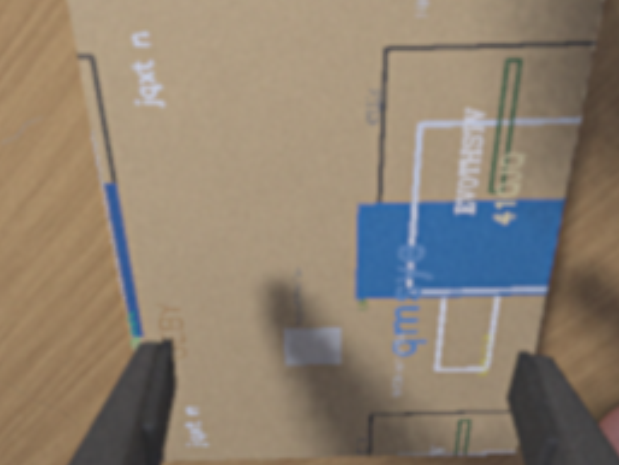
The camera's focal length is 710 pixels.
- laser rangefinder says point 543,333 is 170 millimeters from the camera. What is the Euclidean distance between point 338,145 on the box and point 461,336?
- I get 49 millimeters.
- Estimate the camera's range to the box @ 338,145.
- Depth: 112 millimeters.
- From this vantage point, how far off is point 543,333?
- According to the information above, 170 millimeters.
